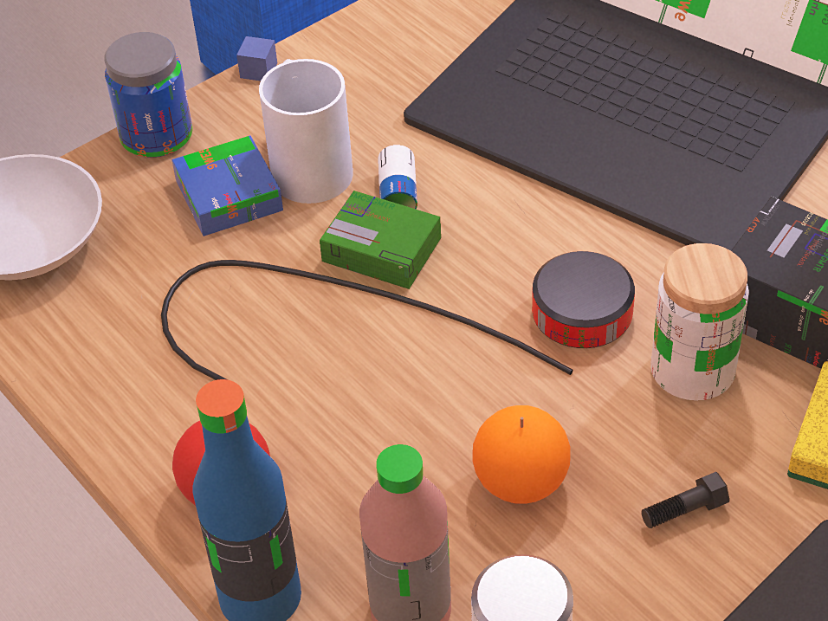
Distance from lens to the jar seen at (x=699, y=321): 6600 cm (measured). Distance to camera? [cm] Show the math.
6600 cm can't be right, so I'll go by the picture.
Actual size ≈ 13.0 cm
Edge pixels: (691, 400), (708, 243)
Apparent size = √((708 − 691)² + (400 − 243)²) = 158 px
Focal length ≈ 1640 px
Distance = focal length × actual size ÷ apparent size = 1640 × 13.0 ÷ 158 = 134.9 cm
